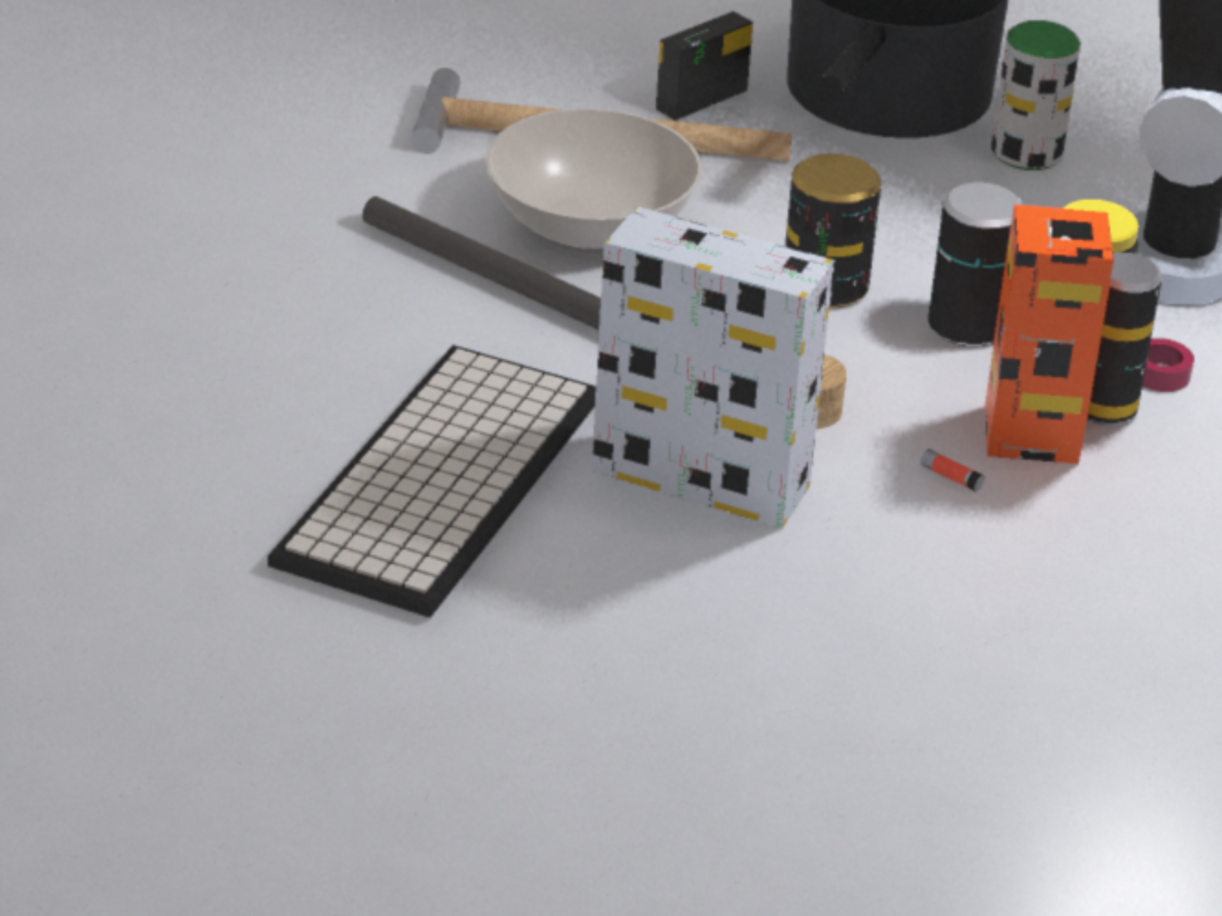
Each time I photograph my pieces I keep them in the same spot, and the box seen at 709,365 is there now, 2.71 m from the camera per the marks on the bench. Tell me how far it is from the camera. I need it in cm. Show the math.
Depth ≈ 271.0 cm (as stated)
No estimate is needed, so the answer is 271.0 cm.
